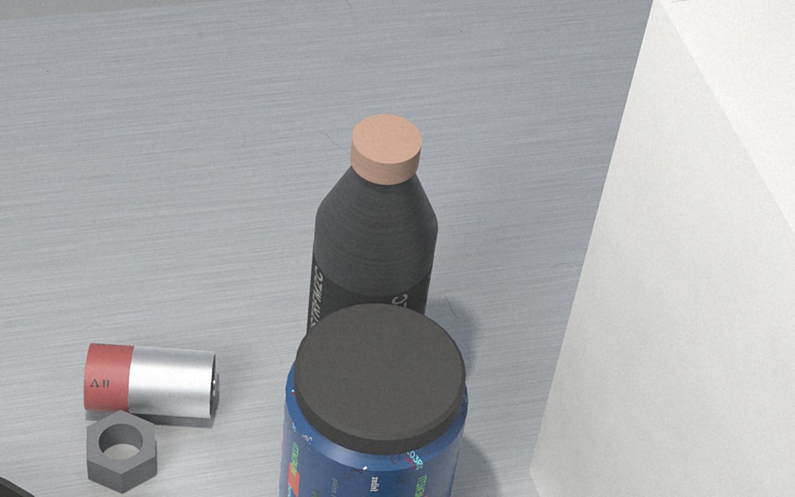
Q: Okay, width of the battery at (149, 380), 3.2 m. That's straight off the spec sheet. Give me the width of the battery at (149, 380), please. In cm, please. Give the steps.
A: 3.2 m can't be right, so I'll go by the picture.
Depth ≈ 80.6 cm
Endpoints: (147, 414), (152, 347)
Size in pixels = sqrt((152 - 147)^2 + (414 - 347)^2) = 67 px
Focal length ≈ 1660 px
Real size = depth * size in pixels / focal length = 80.6 * 67 / 1660 = 3.3 cm
